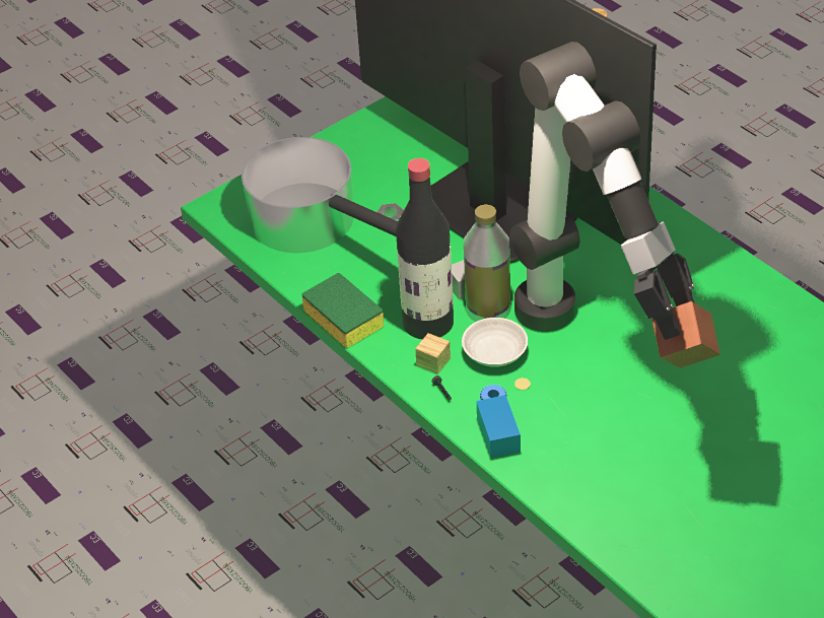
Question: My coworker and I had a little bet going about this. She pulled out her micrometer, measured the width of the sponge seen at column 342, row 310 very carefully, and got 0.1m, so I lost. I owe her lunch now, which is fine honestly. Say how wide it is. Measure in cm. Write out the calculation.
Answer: Physical size = 10.0 cm (your figure)
No estimate is needed, so the answer is 10.0 cm.
